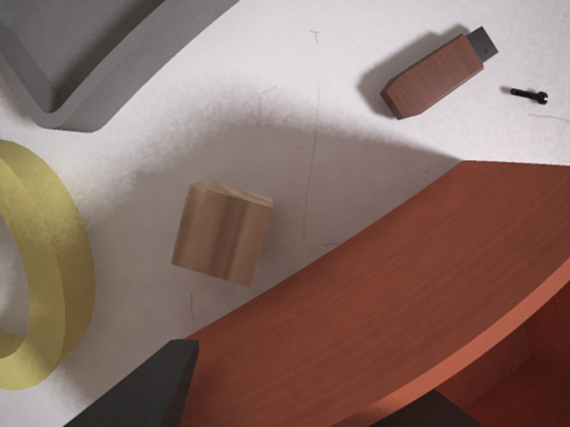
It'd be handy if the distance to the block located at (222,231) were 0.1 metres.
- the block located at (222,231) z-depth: 0.098 metres
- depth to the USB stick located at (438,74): 0.108 metres
